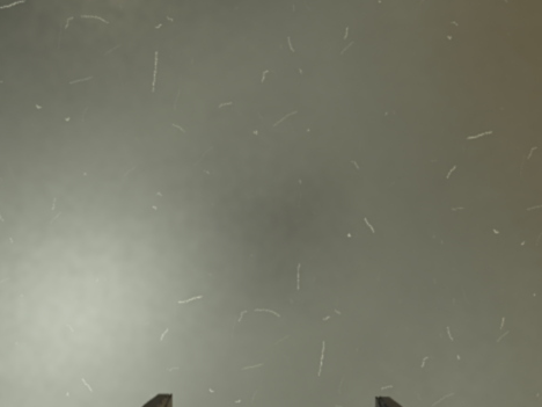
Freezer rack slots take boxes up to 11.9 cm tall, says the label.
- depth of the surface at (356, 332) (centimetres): 22
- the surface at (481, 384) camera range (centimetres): 22.4
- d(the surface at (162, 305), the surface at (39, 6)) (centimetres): 17.2
